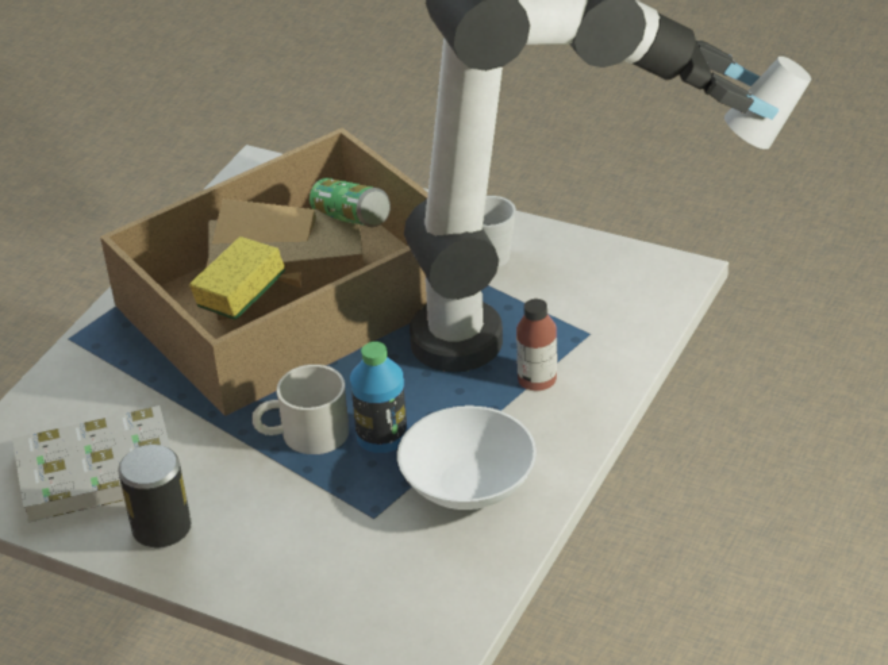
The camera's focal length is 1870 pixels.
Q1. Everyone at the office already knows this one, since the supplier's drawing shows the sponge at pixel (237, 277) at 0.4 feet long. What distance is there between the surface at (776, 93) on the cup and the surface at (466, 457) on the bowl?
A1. 2.1 feet

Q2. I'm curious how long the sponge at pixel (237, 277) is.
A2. 0.4 feet

